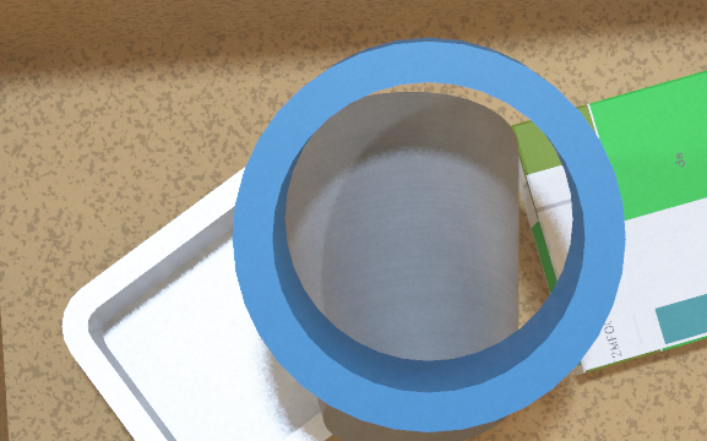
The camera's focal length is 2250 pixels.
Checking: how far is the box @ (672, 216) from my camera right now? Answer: 0.726 m.
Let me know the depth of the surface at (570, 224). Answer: 0.725 m.
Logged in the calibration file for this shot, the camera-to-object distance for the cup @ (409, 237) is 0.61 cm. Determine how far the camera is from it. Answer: About 0.613 m, going by the photo. Is 0.61 cm a typo?
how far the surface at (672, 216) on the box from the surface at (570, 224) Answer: 0.033 m.
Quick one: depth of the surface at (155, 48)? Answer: 0.757 m.
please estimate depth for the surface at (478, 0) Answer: 0.733 m.
